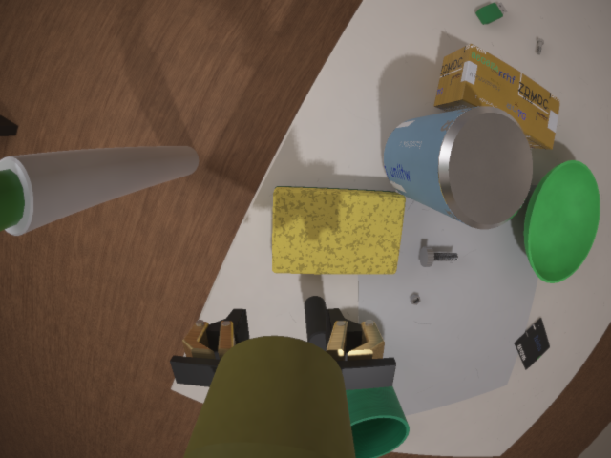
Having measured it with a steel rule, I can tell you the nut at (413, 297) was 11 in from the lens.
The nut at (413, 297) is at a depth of 11 in.
